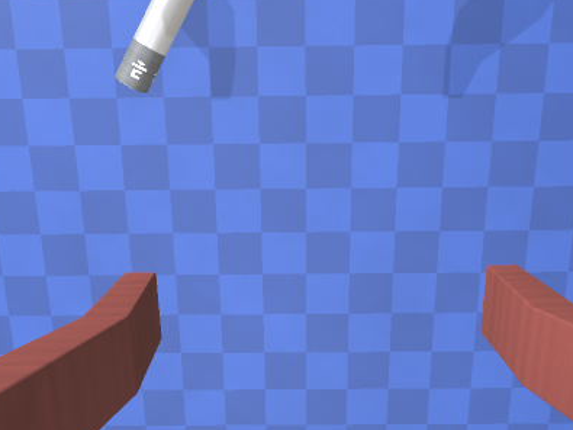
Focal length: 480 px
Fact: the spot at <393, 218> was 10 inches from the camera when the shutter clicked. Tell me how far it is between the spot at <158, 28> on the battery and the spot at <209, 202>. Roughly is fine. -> 3 inches
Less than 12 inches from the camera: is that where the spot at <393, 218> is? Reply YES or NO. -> YES
